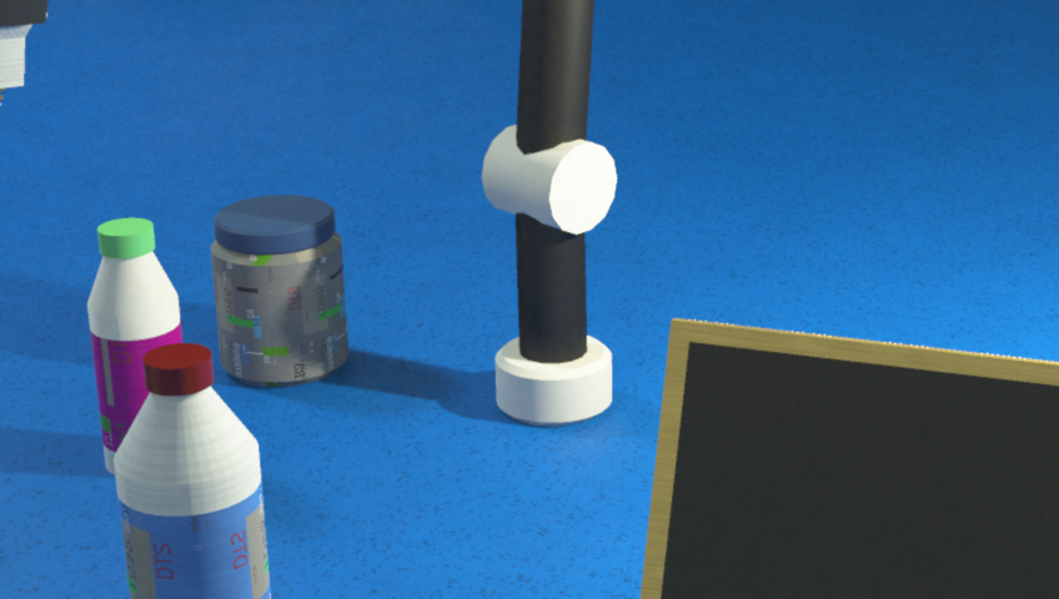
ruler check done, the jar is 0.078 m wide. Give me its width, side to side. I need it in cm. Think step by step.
True size ≈ 7.8 cm (from the question)
So the width is 7.8 cm.
